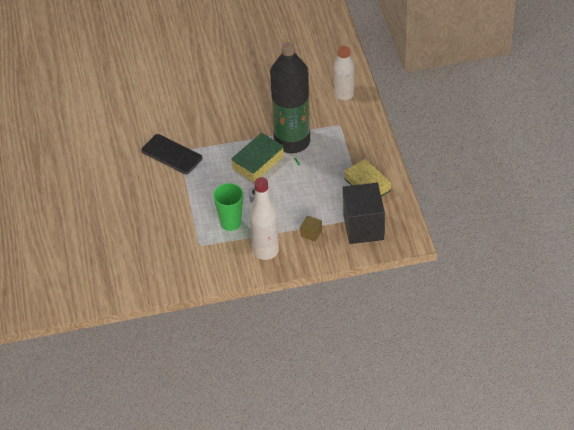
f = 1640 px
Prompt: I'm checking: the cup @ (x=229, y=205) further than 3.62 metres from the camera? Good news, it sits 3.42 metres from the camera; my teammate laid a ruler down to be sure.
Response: No

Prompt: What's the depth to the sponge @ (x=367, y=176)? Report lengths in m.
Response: 3.54 metres

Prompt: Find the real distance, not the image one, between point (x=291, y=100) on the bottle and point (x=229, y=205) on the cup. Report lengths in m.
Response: 0.27 metres

